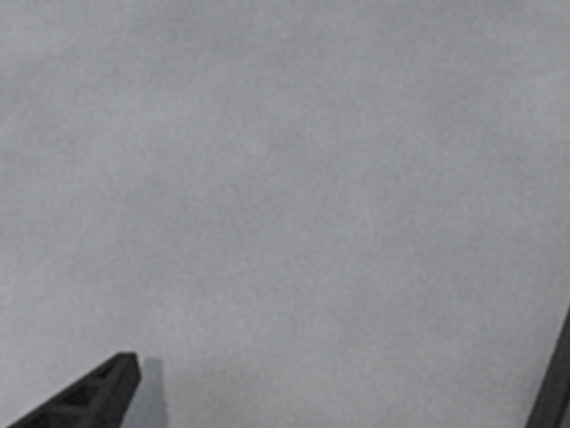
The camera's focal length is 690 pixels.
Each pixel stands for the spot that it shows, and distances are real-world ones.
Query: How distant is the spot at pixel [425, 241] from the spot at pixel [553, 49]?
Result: 9.2 centimetres.
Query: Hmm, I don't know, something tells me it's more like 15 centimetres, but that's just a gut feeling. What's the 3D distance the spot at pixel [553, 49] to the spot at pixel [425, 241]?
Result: 9.2 centimetres.
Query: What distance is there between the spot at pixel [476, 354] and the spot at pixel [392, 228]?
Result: 4.2 centimetres.
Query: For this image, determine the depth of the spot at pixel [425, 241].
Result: 17.4 centimetres.
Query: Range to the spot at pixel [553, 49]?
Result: 21.5 centimetres.
